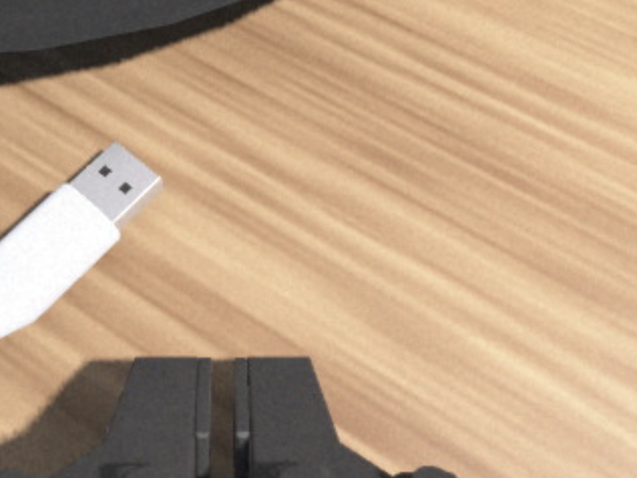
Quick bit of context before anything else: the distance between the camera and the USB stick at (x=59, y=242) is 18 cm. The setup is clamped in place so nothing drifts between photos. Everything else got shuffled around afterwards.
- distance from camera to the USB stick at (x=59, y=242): 18 cm
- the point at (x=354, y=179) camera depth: 20 cm
